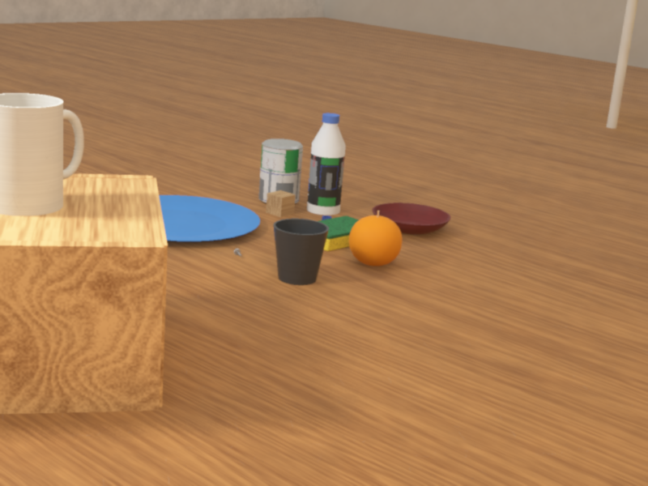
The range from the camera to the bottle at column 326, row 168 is 69 inches.
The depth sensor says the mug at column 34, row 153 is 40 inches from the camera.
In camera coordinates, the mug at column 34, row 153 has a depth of 40 inches.
